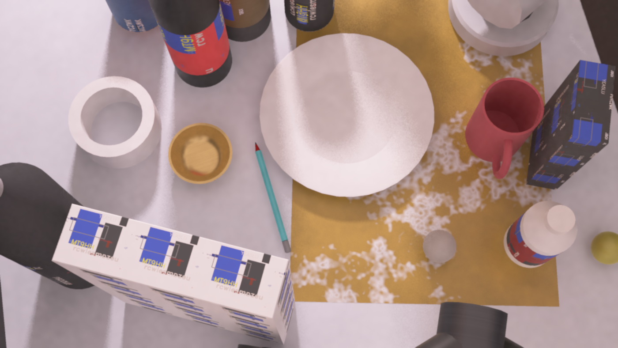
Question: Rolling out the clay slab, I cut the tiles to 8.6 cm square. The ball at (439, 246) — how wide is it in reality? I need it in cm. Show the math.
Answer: Depth ≈ 93.0 cm
Opposite edges: (423, 246), (456, 246)
Apparent size = 456 - 423 = 33 px
Focal length ≈ 790 px
True size = depth · apparent size / focal length = 93.0 · 33 / 790 = 3.9 cm
